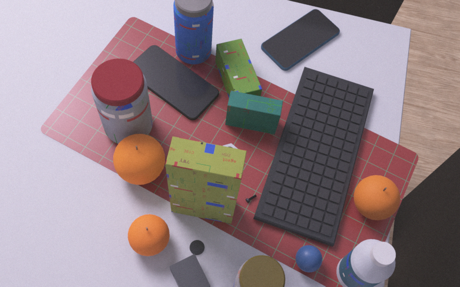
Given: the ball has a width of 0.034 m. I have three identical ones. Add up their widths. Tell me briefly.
That would be 0.102 m.
